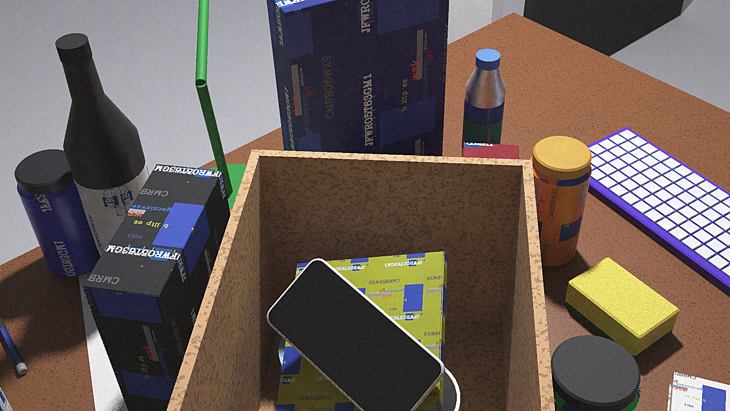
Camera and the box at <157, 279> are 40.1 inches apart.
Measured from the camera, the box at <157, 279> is 40.1 inches away.
